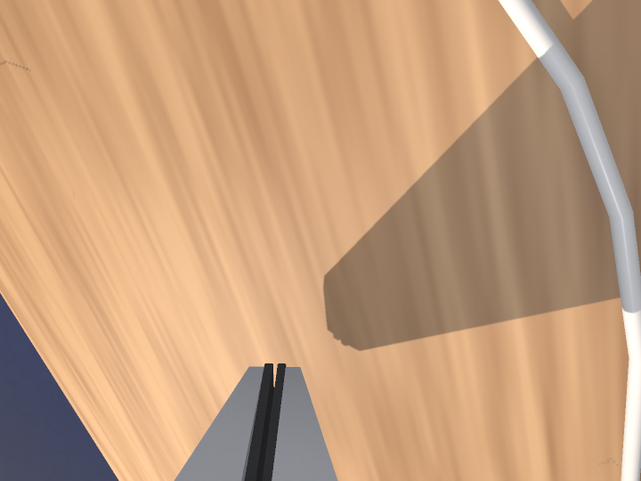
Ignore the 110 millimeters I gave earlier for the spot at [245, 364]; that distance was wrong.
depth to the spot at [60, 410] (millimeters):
2156
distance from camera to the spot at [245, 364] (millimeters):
141
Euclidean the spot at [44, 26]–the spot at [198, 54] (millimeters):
45
